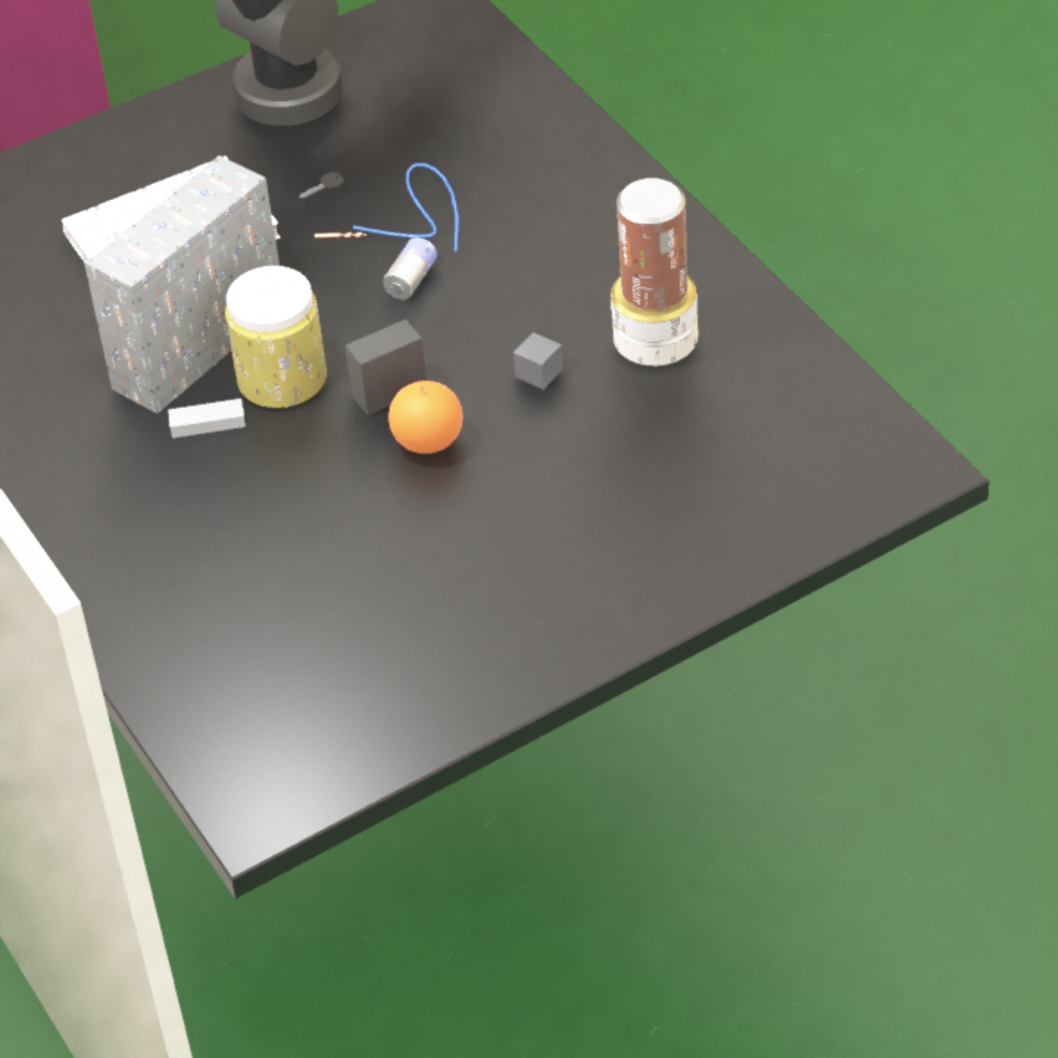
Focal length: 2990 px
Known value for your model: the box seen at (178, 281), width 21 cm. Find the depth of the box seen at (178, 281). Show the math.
Real size ≈ 21.0 cm (from the question)
Edge pixels: (104, 351), (271, 217)
Size in pixels = √((271 - 104)² + (351 - 217)²) = 214 px
Depth = focal length · real size / size in pixels = 2990 · 21.0 / 214 = 293.4 cm
